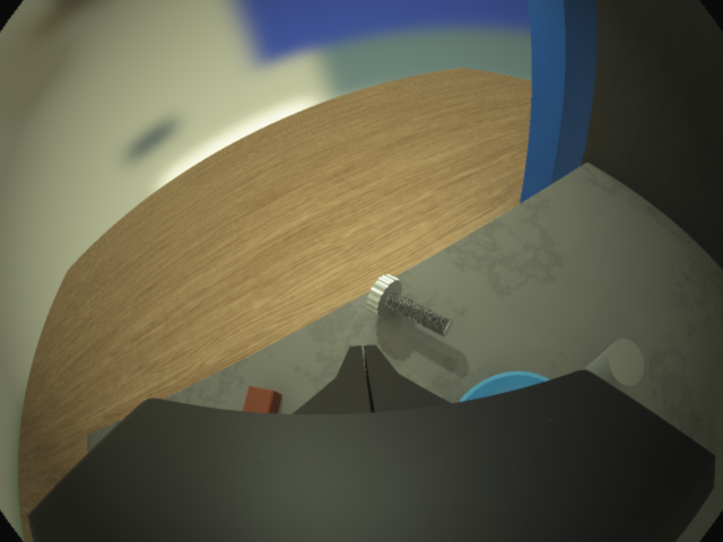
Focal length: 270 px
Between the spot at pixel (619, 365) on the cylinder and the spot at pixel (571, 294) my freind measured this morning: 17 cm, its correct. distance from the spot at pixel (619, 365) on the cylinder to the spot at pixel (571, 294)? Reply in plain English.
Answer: From the spot at pixel (619, 365) on the cylinder to the spot at pixel (571, 294) it is 17 cm.
